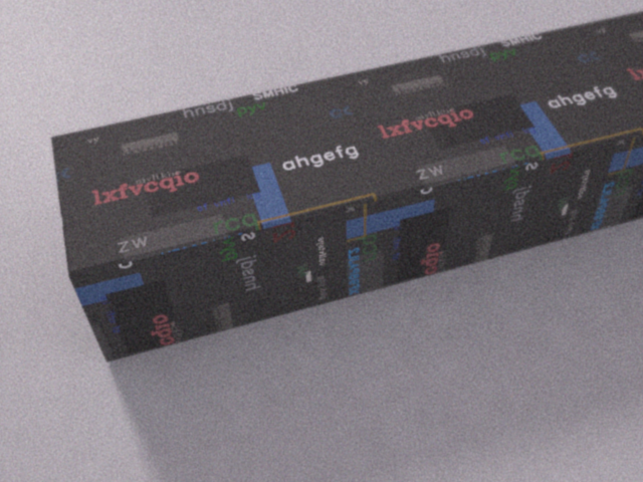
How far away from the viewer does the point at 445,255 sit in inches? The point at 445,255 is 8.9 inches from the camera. 8.9 inches
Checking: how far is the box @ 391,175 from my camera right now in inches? 8.1 inches
